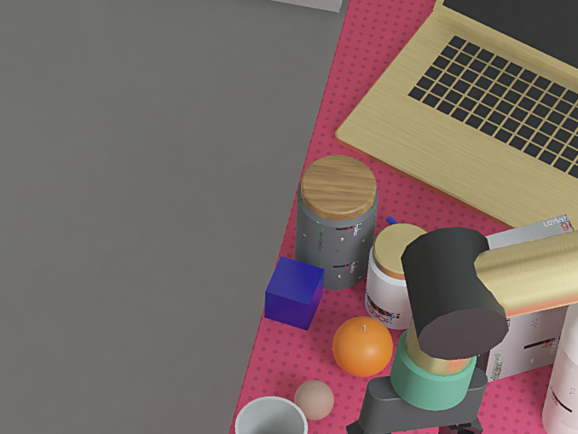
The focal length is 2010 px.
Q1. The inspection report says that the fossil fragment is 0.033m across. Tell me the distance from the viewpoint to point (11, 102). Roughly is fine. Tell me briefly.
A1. 3.2m, roughly.

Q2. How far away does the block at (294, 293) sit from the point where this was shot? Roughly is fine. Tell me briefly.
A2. I'd estimate 2.1m.

